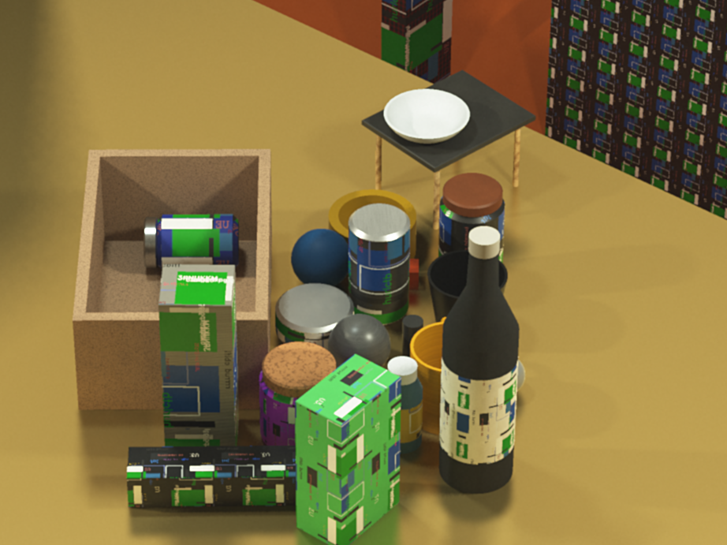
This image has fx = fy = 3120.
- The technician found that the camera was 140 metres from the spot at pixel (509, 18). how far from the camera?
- I think there's been a mix-up: it looks like 5.26 metres, not 140 metres.
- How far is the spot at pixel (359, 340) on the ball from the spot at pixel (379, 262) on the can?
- It comes to 0.1 metres.
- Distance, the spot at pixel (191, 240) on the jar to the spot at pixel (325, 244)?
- About 0.15 metres, straight-line.
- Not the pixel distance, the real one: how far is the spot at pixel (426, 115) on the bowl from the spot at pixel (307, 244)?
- I'd say 0.23 metres.
